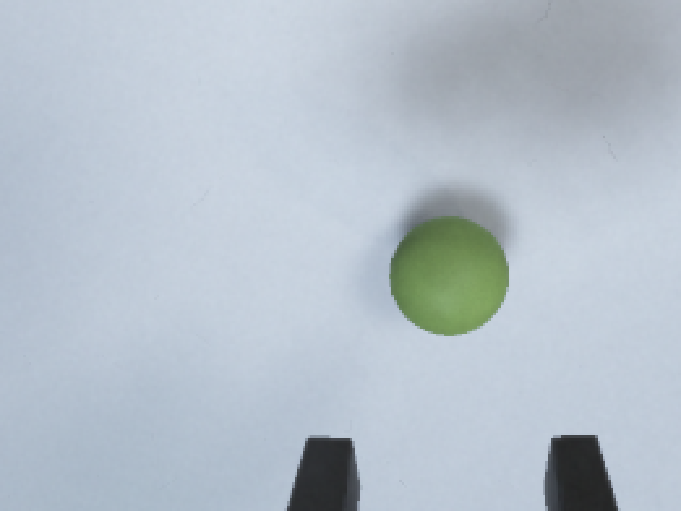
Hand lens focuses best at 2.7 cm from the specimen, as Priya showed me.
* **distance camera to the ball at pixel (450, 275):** 20.7 cm
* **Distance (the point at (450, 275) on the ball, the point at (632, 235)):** 7.2 cm
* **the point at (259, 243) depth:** 26 cm
